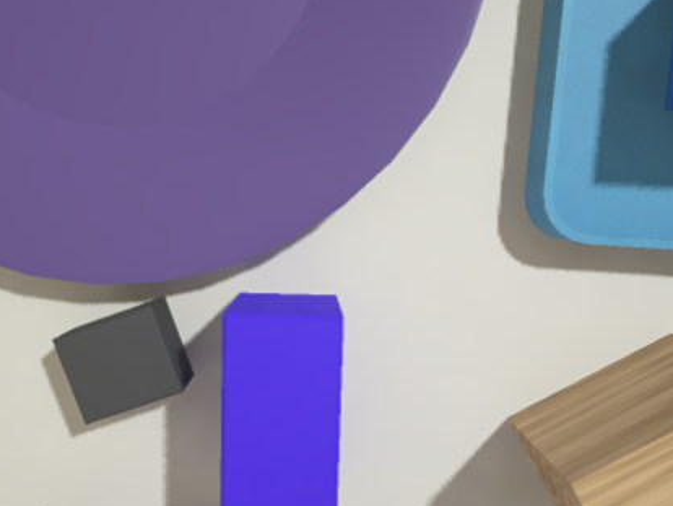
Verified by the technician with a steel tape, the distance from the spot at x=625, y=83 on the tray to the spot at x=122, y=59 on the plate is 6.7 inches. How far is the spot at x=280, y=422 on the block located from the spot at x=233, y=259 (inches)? 2.2 inches
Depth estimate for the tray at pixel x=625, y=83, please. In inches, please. 8.7 inches
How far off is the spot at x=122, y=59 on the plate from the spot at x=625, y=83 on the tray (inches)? 6.7 inches
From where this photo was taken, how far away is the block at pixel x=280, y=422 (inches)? 7 inches
